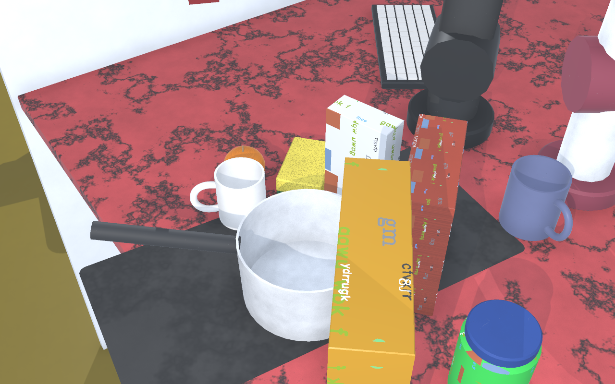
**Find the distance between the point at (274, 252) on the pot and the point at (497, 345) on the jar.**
about 13.5 in

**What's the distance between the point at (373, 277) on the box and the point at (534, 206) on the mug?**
about 18 in

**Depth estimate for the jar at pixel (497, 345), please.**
about 25.4 in

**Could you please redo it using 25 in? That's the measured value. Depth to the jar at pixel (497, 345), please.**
25 in

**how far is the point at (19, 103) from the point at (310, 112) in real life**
about 20.2 in

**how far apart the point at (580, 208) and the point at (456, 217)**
about 7 in

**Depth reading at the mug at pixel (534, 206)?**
about 33.6 in

